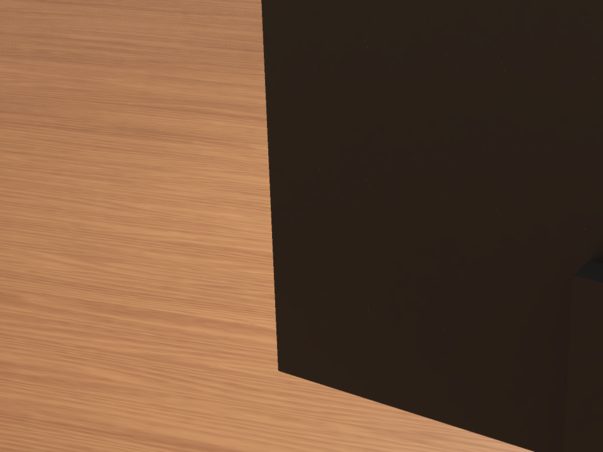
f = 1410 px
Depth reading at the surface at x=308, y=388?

That's 1.293m.

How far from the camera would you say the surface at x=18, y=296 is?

Roughly 1.48m from the viewpoint.

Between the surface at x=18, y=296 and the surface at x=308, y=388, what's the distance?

Just about 0.364m.

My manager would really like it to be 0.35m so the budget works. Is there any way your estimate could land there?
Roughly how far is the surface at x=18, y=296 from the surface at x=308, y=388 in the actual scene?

It comes to 0.364m.

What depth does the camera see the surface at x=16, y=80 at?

Roughly 2.125m.

